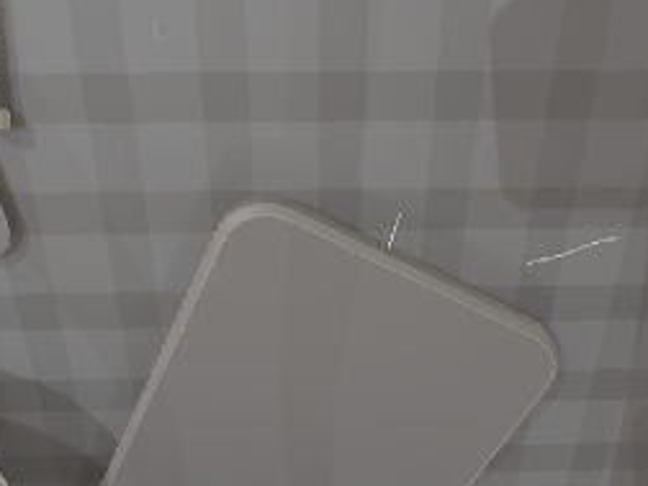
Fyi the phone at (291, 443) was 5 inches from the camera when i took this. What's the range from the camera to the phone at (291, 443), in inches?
5

